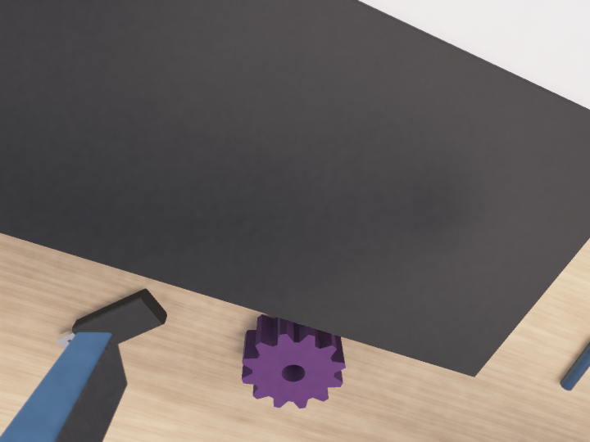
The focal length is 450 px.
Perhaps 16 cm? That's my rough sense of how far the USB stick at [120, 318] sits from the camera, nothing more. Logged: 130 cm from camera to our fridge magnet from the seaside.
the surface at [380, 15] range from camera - 12.3 cm
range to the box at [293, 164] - 14.3 cm
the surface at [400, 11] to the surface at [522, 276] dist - 10.4 cm
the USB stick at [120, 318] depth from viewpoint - 20.8 cm
